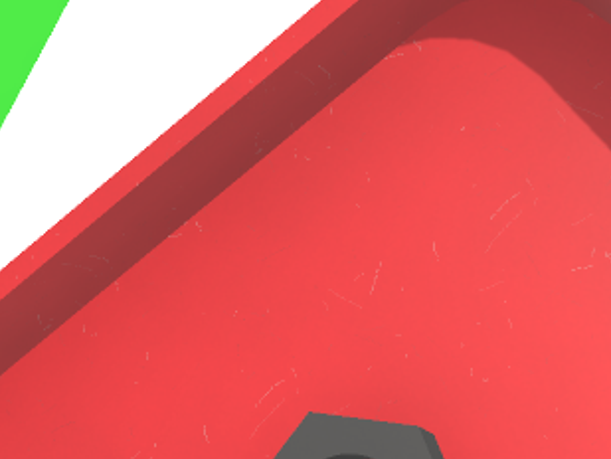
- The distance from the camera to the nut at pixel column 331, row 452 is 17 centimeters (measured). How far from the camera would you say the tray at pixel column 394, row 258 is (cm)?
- 19.4 centimeters.
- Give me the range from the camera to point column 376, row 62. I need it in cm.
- Depth: 20.4 centimeters.
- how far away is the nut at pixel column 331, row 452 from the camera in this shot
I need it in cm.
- That's given as 17 centimeters.
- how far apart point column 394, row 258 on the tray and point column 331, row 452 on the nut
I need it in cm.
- 4.1 centimeters
